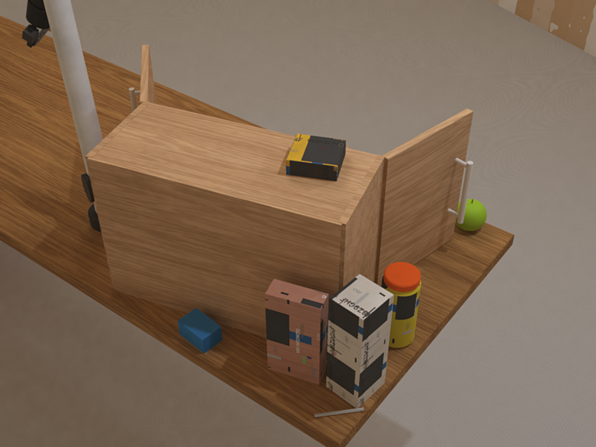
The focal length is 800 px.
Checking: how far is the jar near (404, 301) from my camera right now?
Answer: Approximately 1.291 m.
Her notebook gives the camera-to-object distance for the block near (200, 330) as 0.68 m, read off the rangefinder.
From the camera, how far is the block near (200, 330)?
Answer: 0.68 m.
